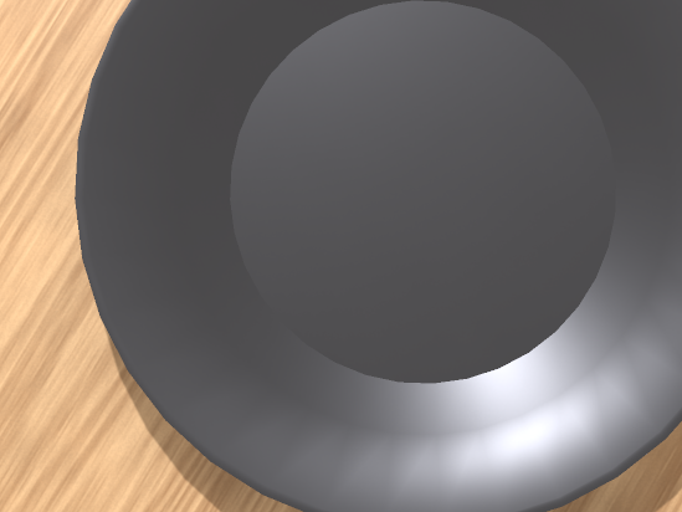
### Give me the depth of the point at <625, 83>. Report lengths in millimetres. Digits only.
548

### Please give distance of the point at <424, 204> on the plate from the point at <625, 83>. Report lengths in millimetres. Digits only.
77

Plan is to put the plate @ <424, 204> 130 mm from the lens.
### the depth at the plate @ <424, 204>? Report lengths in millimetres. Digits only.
550

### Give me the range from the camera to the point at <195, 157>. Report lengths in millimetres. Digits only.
550

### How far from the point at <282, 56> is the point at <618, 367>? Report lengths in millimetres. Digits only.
149

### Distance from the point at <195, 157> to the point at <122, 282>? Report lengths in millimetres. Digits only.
49

